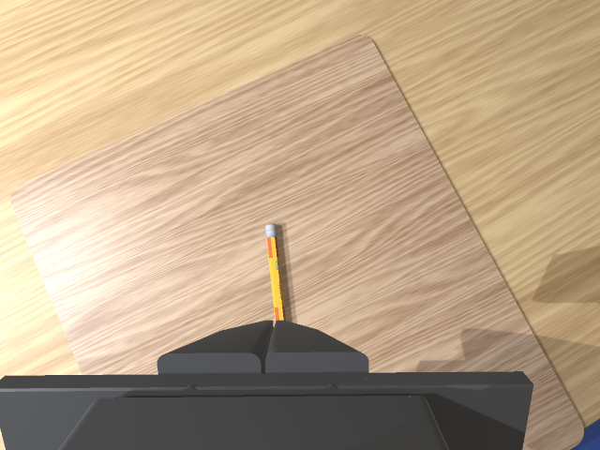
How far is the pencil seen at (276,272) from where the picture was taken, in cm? 26.8 cm
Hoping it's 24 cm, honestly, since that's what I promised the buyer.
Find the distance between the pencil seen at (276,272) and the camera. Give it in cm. 26.8 cm
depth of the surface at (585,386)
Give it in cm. 27.4 cm
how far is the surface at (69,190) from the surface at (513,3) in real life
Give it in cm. 36.2 cm
